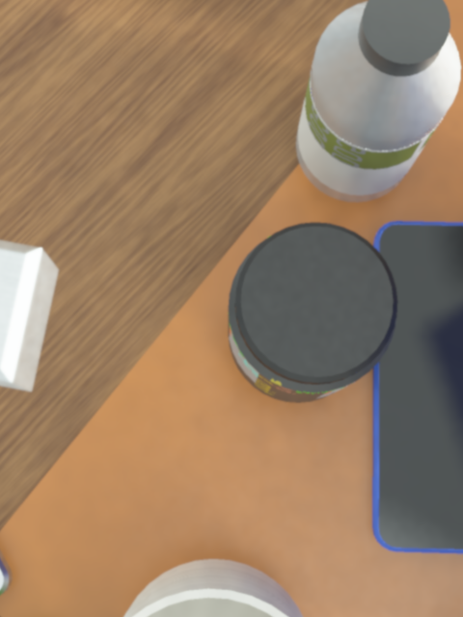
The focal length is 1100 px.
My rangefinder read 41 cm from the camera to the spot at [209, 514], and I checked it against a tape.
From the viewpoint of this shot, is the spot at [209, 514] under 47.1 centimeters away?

yes

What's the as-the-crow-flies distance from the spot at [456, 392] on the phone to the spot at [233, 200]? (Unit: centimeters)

11.2 centimeters

